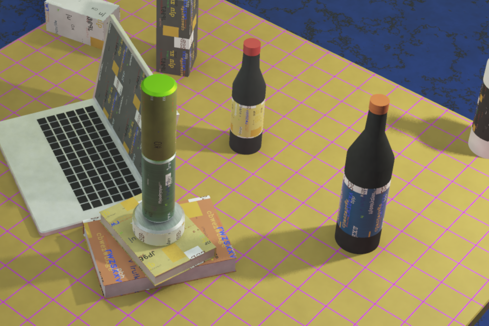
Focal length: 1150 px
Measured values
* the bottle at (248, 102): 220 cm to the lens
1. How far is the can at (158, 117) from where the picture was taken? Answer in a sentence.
The camera depth at the can at (158, 117) is 184 cm.
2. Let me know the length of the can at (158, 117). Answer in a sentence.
Along its longest axis, the can at (158, 117) measures 15 cm.
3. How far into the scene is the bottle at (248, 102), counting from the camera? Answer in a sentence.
Along the camera's viewing axis, the bottle at (248, 102) is 220 cm out.
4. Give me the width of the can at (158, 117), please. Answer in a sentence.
The true width of the can at (158, 117) is 6 cm.
